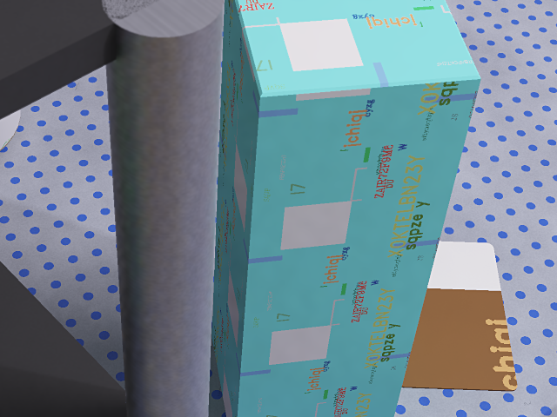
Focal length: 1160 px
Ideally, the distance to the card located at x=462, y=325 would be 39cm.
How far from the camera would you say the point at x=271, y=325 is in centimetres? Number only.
42

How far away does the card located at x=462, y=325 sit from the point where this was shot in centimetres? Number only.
54

